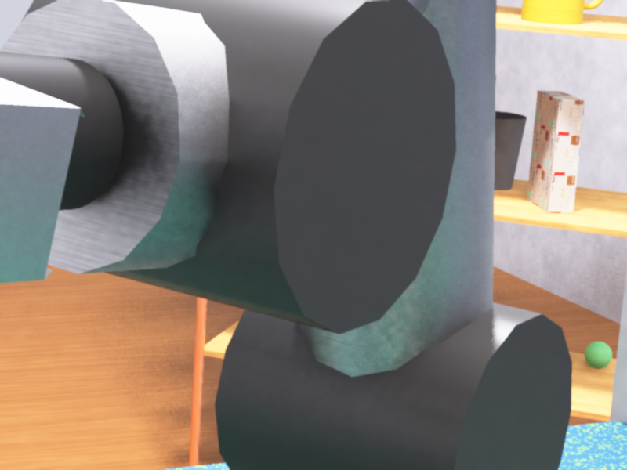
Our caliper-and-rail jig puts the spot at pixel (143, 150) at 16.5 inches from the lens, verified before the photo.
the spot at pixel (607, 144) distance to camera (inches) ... 144.7
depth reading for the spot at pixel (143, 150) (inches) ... 16.5
